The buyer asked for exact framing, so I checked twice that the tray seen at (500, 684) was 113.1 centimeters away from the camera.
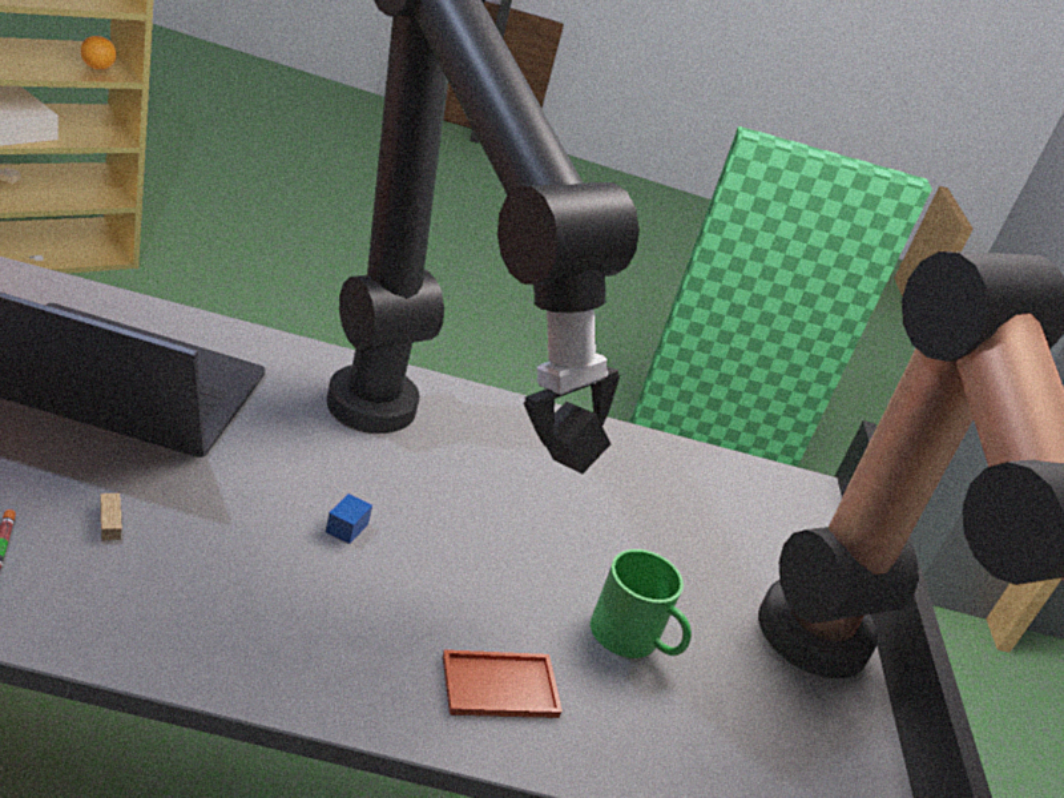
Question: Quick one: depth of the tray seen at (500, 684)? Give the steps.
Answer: Distance ≈ 113.1 cm (given)
No estimate is needed, so the answer is 113.1 cm.
